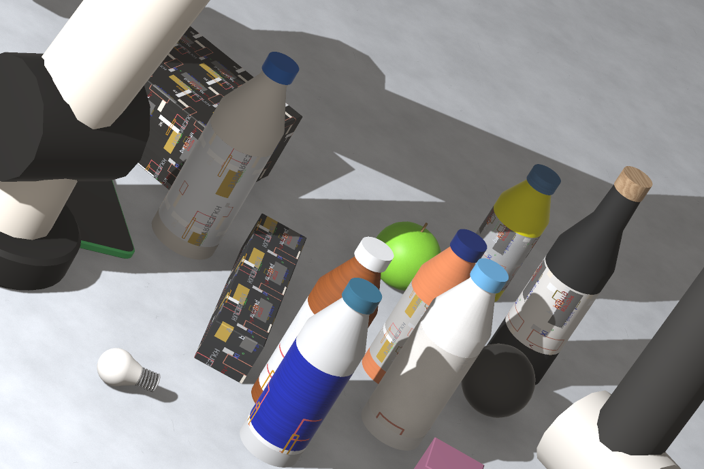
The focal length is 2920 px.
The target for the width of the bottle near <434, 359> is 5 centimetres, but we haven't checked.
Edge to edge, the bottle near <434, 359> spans 6 centimetres.
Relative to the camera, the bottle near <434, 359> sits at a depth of 247 centimetres.
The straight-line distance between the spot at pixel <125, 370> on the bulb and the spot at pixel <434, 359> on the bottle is 27 centimetres.
